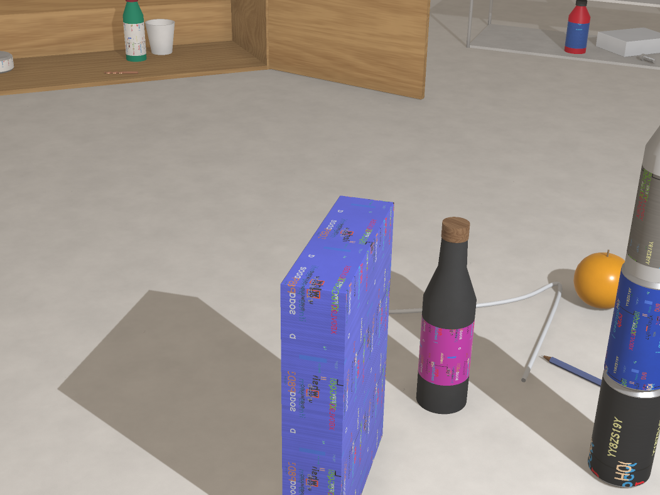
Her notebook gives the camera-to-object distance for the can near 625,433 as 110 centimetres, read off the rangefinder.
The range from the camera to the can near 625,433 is 110 centimetres.
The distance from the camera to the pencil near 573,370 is 135.7 centimetres.
